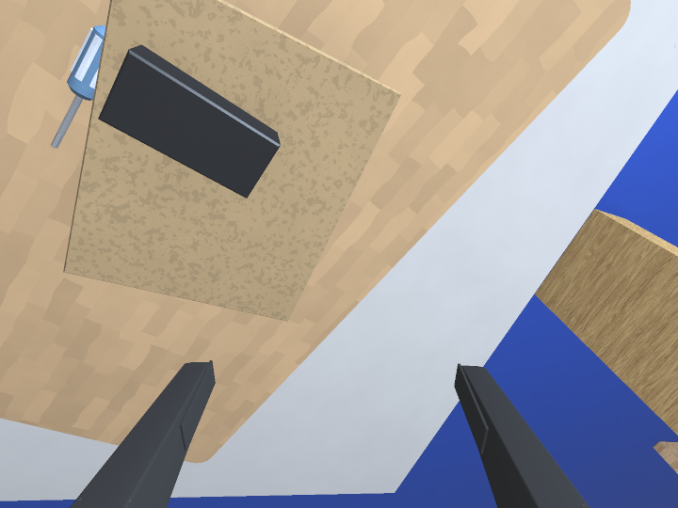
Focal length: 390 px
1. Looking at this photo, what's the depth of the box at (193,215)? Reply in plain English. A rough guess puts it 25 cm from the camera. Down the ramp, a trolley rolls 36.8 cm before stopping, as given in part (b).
I'd say 20.6 cm.
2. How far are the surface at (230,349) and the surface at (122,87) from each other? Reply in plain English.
I'd say 27.9 cm.
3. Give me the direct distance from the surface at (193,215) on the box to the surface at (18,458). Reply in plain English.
39 cm
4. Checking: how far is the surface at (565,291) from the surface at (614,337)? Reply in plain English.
~23 cm
